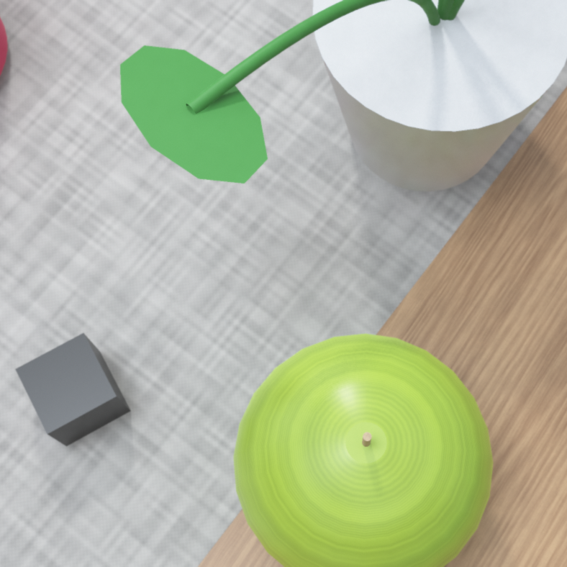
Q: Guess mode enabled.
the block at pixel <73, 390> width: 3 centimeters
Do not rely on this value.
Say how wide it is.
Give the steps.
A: Depth ~ 35.1 cm
Edges: (35, 410), (109, 371)
Size in the image = sqrt((109 - 35)**2 + (410 - 371)**2) = 84 px
Focal length ~ 1010 px
Actual size = depth * size in the image / focal length = 35.1 * 84 / 1010 = 2.9 cm
